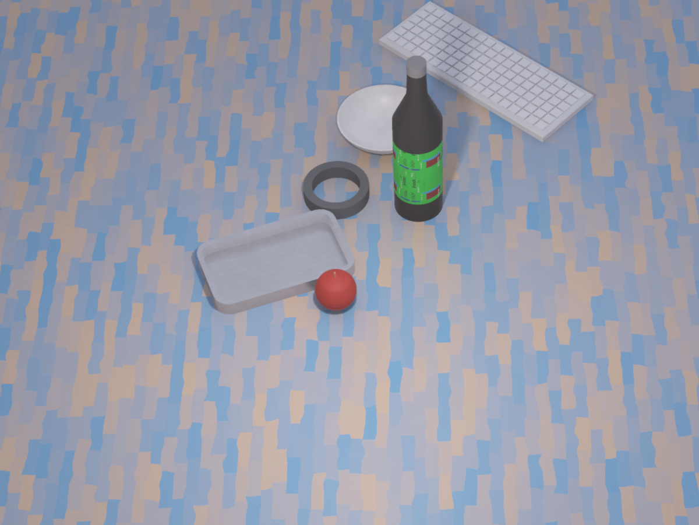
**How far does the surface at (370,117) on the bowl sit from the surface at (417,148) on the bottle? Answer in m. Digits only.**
0.29

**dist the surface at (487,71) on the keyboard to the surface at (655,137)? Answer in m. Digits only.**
0.3

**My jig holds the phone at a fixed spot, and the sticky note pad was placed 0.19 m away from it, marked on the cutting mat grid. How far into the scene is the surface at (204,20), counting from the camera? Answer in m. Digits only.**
3.23

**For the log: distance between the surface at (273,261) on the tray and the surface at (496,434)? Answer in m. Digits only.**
0.47

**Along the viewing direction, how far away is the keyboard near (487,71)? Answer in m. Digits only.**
3.09

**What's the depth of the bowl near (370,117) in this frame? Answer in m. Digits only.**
3.05

